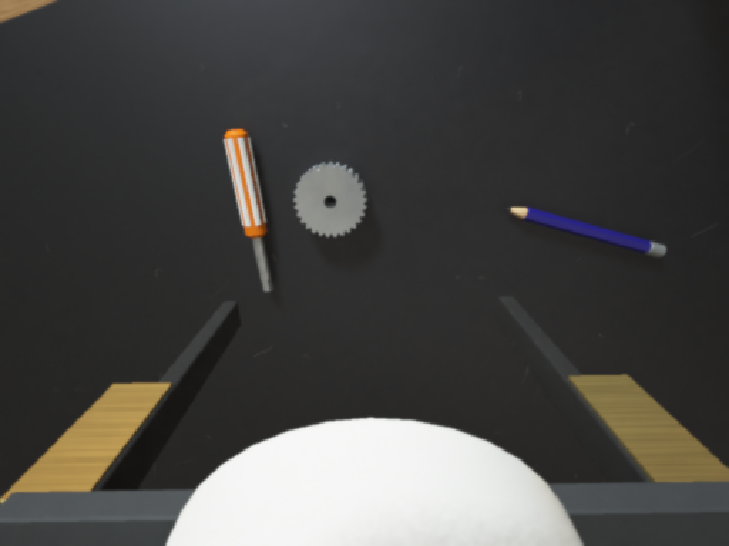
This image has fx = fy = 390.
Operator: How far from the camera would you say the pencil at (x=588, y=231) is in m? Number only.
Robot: 0.277
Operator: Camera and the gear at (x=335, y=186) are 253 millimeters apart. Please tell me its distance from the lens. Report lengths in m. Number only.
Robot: 0.253
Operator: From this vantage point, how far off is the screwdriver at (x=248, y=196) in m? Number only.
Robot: 0.259
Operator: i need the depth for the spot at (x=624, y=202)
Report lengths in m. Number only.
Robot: 0.278
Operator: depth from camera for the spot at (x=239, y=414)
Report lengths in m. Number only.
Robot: 0.343
